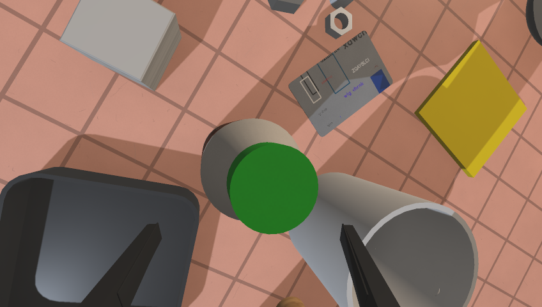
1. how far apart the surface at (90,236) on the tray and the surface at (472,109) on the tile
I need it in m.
0.348
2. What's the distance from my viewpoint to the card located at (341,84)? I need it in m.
0.231
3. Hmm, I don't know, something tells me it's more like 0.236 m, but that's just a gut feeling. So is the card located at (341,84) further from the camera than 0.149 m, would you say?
Yes.
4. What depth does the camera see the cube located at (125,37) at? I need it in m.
0.15
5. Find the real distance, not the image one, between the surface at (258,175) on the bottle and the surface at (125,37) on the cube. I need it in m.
0.124
